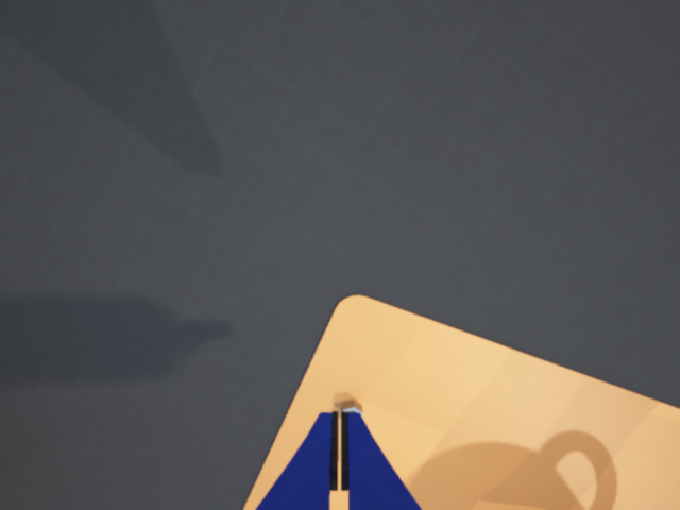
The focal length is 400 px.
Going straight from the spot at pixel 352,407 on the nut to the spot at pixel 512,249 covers 4 inches.
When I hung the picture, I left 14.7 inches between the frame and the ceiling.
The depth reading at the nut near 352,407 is 7.4 inches.
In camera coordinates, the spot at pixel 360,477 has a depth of 3.7 inches.
